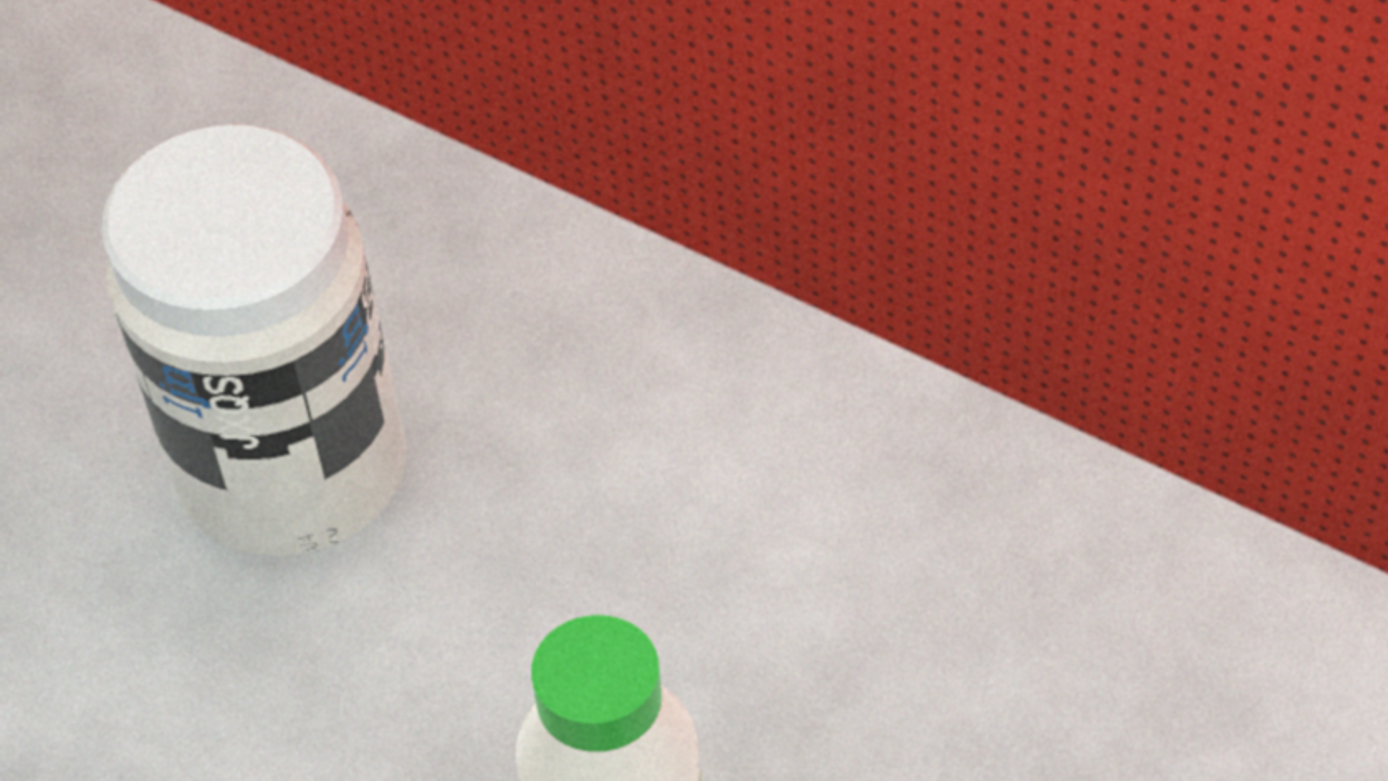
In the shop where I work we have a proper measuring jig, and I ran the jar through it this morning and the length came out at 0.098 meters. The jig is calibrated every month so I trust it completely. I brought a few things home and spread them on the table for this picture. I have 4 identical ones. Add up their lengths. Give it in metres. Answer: 0.392 meters
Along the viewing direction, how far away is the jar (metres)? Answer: 0.633 meters
